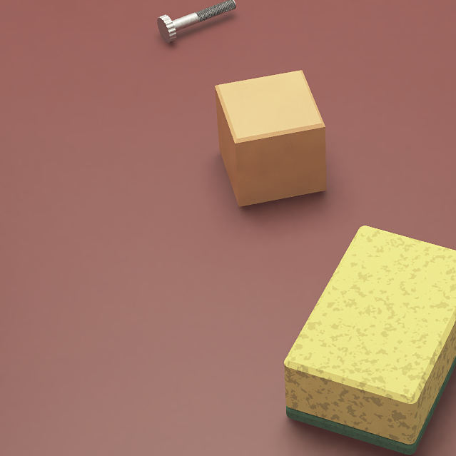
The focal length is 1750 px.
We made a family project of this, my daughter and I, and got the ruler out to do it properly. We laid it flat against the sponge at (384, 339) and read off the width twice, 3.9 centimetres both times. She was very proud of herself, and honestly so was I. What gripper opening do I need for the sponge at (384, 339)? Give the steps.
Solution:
Physical span: about 3.9 cm, as given
So the width is 3.9 cm.
